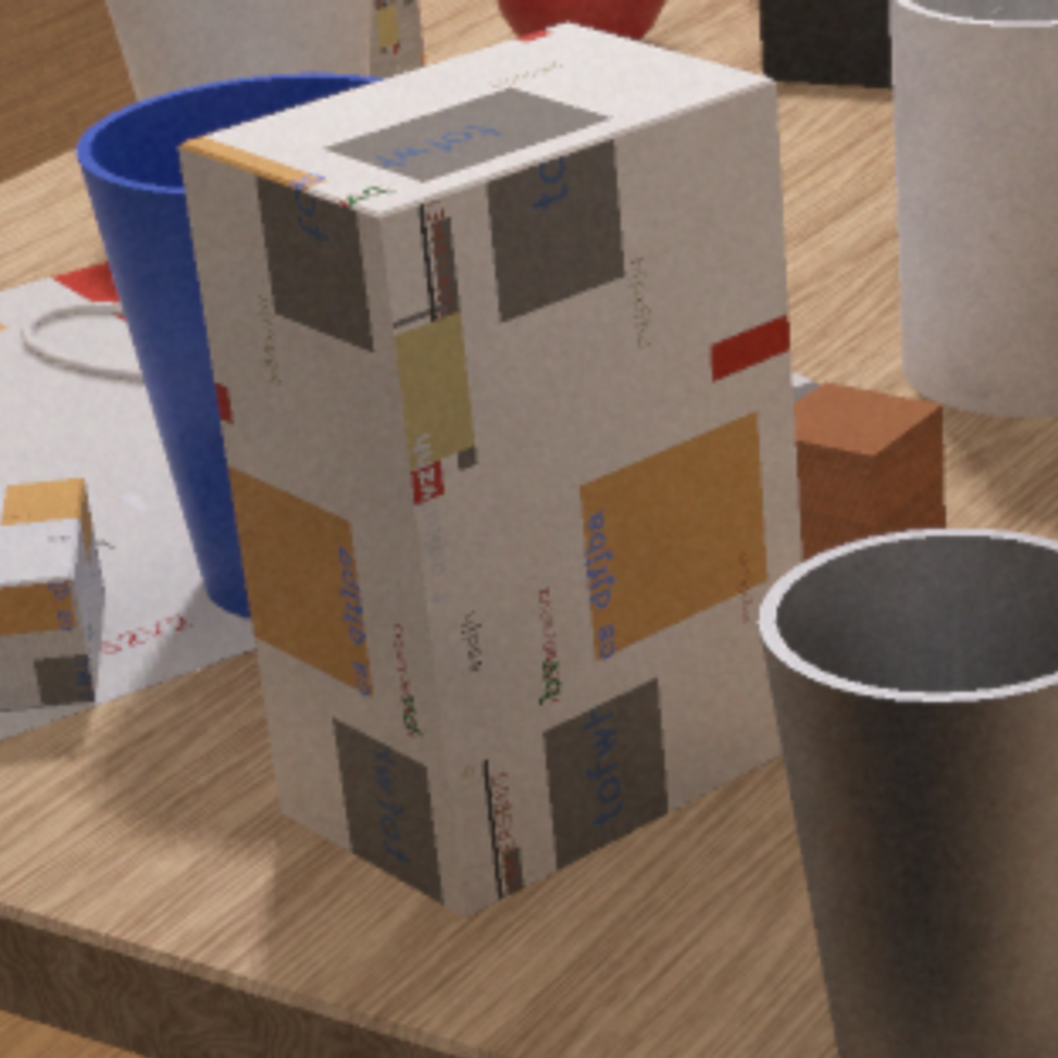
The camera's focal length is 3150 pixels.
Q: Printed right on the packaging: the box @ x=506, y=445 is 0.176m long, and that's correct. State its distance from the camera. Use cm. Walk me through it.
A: True size = 17.6 cm (your figure)
Endpoints: (467, 56), (589, 851)
Apparent size = √((589 − 467)² + (851 − 56)²) = 804 px
Distance from the camera = focal length × true size / apparent size = 3150 × 17.6 / 804 = 69.0 cm
